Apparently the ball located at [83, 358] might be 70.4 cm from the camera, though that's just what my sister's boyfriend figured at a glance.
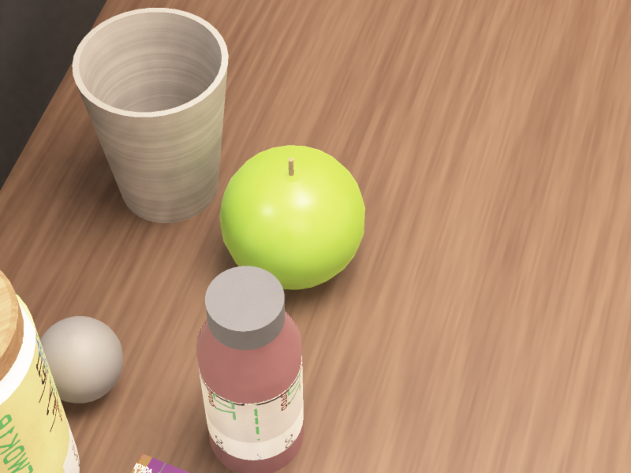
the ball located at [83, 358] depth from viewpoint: 52.2 cm
